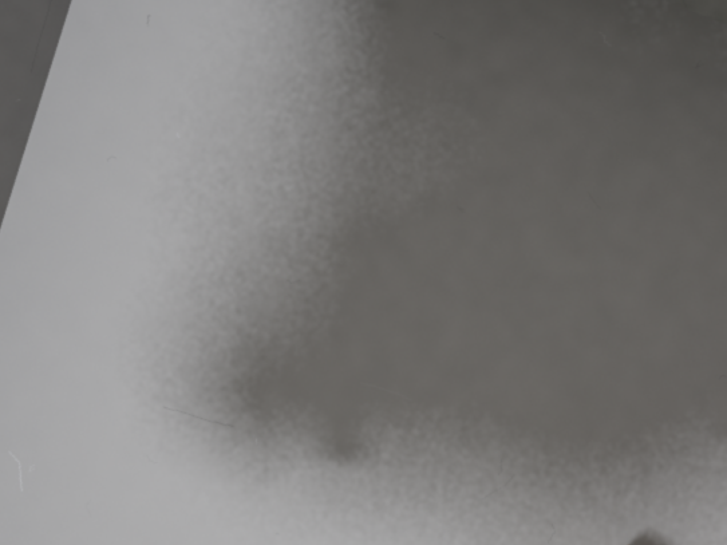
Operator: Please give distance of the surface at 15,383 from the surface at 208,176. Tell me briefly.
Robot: ~5.6 cm
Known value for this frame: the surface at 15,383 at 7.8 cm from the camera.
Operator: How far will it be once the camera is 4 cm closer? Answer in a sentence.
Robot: That would be 3.8 cm.
